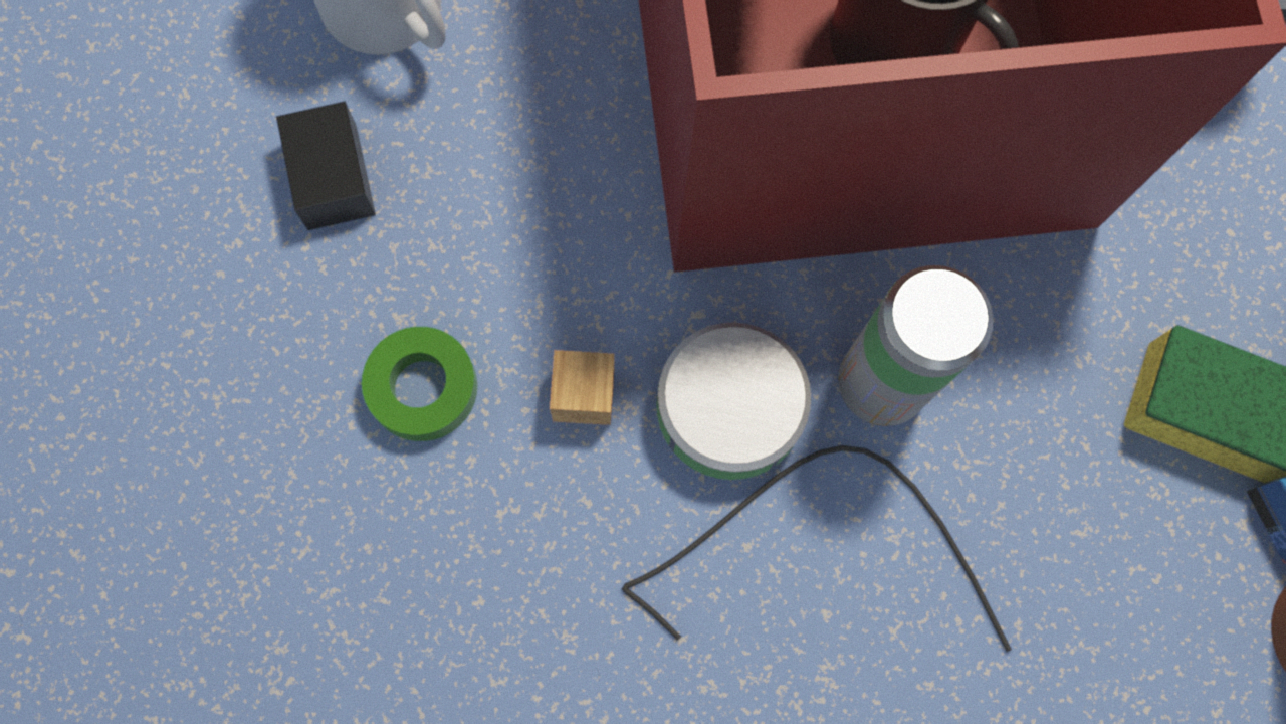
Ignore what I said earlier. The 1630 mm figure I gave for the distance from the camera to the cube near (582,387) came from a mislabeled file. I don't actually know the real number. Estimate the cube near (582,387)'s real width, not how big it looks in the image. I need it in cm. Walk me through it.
Distance ≈ 67.9 cm
Endpoints: (552, 385), (612, 389)
Apparent span = √((612 - 552)² + (389 - 385)²) = 60 px
Focal length ≈ 1230 px
Real span = distance × apparent span / focal length = 67.9 × 60 / 1230 = 3.3 cm
